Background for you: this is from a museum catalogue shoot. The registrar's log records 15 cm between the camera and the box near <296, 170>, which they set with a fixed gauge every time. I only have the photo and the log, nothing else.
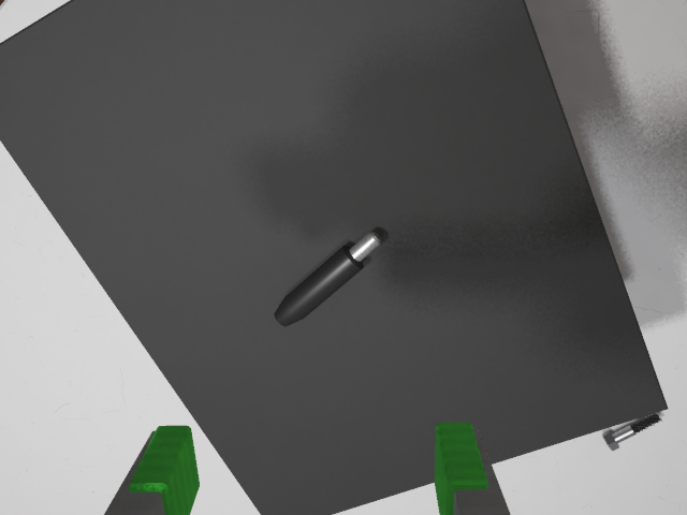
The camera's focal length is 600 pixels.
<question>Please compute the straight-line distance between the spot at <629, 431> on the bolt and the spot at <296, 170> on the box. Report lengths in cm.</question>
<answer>approximately 19.7 cm</answer>
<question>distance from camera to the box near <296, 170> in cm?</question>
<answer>15 cm</answer>
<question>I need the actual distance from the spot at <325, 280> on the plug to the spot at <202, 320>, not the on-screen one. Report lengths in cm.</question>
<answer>approximately 4.1 cm</answer>
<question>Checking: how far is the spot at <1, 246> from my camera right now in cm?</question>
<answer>approximately 24.9 cm</answer>
